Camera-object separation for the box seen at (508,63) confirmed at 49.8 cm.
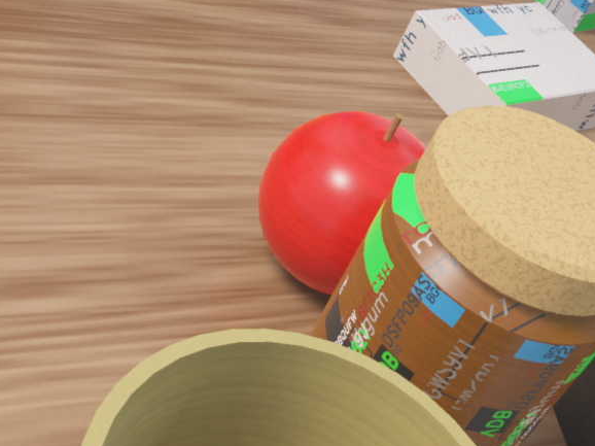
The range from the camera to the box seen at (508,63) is 49.8 cm.
